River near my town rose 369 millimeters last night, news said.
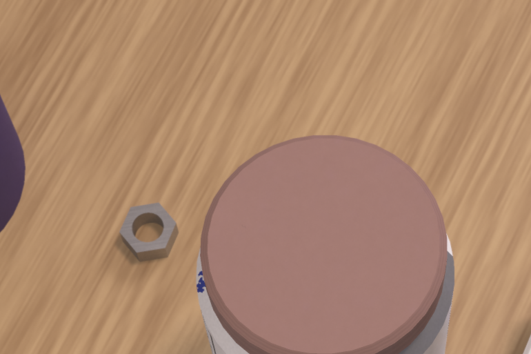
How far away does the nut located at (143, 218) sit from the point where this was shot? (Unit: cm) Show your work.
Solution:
True span ≈ 1.8 cm
Opposite edges: (121, 236), (176, 227)
Span in the image = √((176 - 121)² + (236 - 227)²) = 56 px
Focal length ≈ 1690 px
Depth = focal length × true span / span in the image = 1690 × 1.8 / 56 = 54.3 cm
